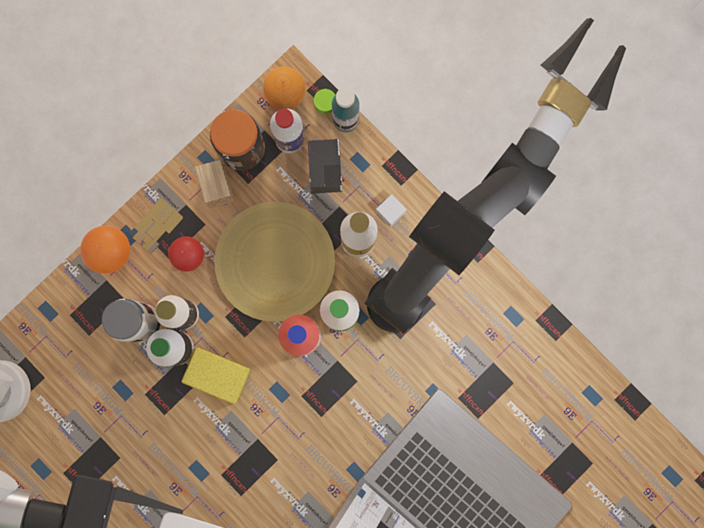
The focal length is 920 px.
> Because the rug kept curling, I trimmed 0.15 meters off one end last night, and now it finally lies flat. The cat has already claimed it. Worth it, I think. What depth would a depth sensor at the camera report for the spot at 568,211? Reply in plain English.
Somewhere near 2.45 meters.
